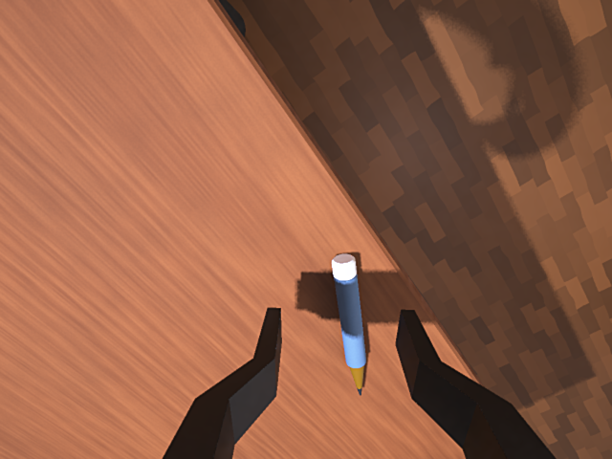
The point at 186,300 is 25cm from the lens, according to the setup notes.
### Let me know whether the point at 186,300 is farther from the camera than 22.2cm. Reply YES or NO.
YES.

